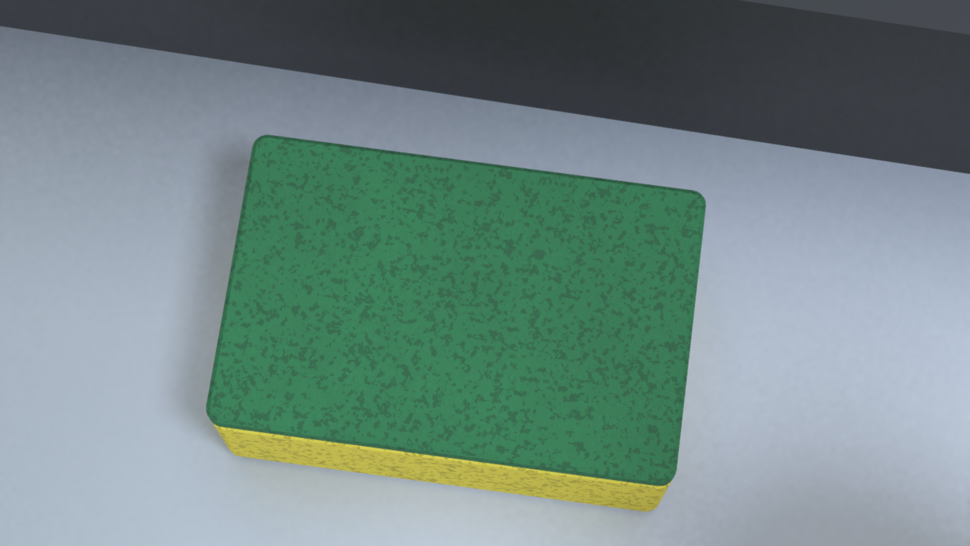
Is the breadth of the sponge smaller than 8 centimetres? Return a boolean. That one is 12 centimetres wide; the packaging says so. False
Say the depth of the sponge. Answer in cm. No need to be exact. Approximately 51 centimetres.
